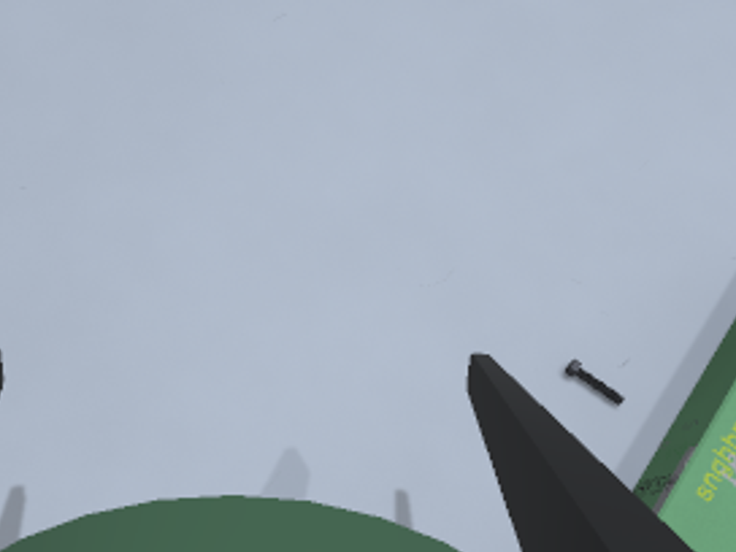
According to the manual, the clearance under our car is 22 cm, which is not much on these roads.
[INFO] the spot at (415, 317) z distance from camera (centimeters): 26
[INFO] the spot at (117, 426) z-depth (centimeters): 23
